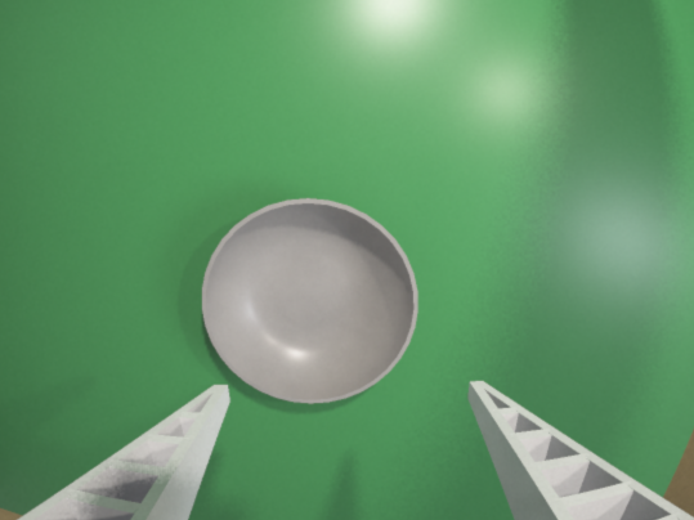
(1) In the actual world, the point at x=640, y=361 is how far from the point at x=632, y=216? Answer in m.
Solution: 0.151 meters.
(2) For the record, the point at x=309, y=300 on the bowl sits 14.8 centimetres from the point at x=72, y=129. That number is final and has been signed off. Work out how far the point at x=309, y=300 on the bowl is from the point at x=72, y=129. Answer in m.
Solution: 0.148 meters.
